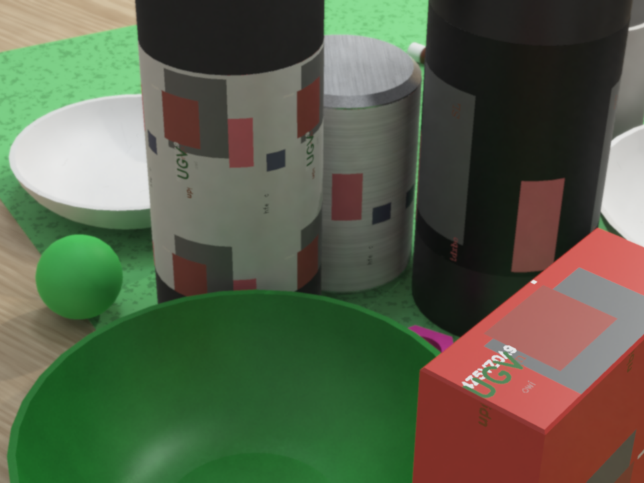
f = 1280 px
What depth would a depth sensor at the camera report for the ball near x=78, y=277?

About 582 mm.

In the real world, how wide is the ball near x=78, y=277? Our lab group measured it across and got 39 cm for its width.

I think there's been a mix-up: it looks like 39 mm, not 39 cm.

